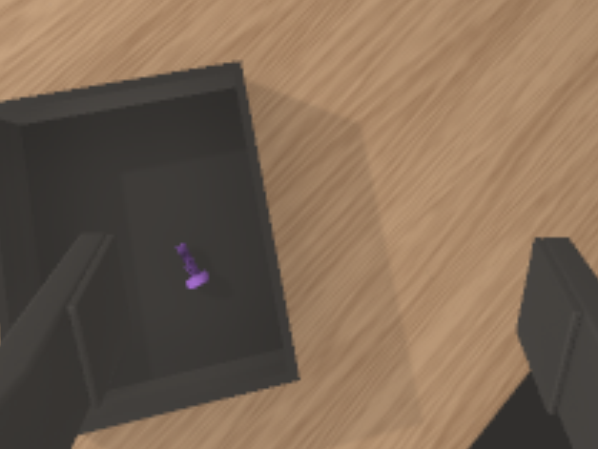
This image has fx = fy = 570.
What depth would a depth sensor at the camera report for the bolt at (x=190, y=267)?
30.6 cm

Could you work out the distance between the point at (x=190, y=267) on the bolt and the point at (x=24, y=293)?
7.7 cm

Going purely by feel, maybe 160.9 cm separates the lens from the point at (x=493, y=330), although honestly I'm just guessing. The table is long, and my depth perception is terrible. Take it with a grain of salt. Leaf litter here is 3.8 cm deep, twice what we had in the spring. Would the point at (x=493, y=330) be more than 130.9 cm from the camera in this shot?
nope

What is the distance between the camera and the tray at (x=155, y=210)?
31.1 cm

